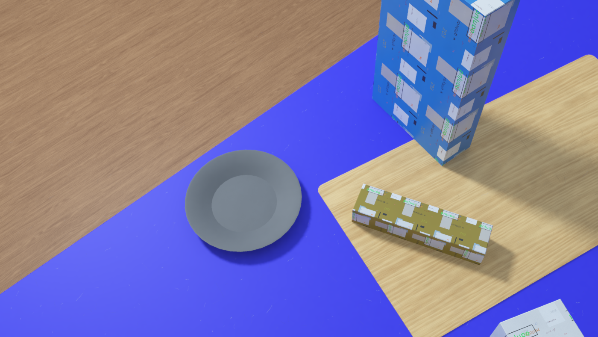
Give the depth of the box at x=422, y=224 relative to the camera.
Maybe 87.1 centimetres.
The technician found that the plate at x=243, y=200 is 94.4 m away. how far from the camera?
That 94.4 m doesn't fit this picture. I'd estimate 94.4 centimetres.
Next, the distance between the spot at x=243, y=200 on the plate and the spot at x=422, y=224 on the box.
I'd say 27.2 centimetres.
